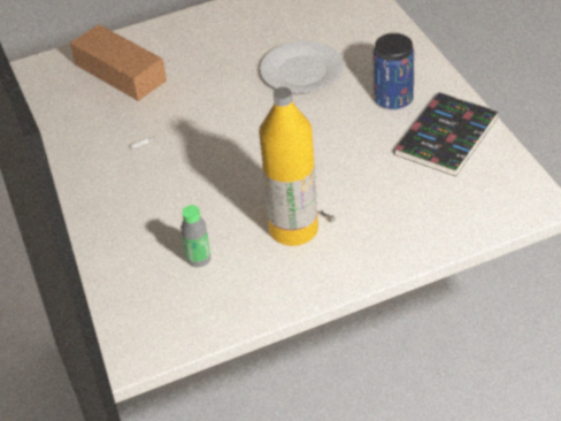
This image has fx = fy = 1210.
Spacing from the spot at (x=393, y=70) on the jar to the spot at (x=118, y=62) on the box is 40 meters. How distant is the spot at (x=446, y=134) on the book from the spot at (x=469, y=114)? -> around 0.07 meters
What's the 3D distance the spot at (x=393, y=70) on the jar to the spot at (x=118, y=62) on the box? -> Roughly 0.56 meters. The 40 meters figure must have the wrong number or unit.
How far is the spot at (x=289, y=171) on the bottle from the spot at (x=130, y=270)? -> around 0.34 meters
